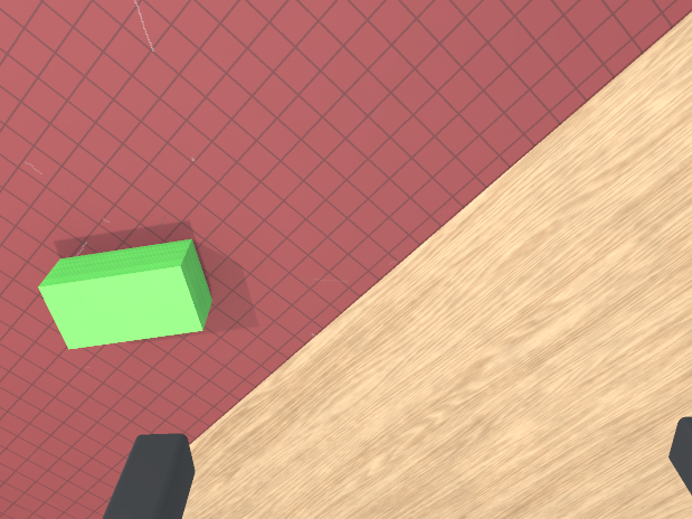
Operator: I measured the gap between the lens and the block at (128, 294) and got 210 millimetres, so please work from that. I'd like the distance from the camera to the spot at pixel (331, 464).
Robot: about 1155 millimetres
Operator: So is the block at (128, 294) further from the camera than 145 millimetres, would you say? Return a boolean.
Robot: true
